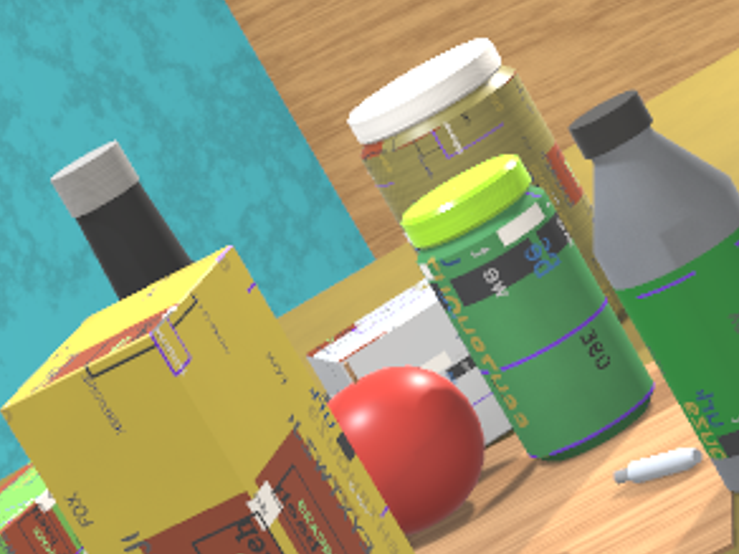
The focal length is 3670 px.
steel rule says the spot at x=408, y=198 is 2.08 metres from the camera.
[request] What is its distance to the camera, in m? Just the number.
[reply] 2.08
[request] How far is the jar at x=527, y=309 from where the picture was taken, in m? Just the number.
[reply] 1.84
